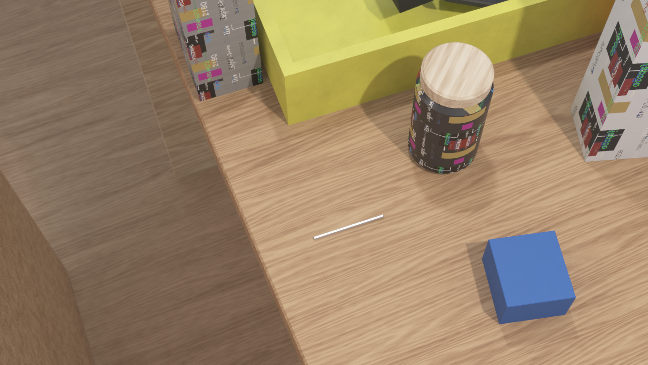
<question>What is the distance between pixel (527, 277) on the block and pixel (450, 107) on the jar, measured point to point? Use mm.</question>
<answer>about 148 millimetres</answer>
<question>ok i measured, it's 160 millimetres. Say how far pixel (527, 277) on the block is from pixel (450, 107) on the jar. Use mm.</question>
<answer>160 millimetres</answer>
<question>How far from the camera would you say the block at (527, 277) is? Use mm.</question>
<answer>about 725 millimetres</answer>
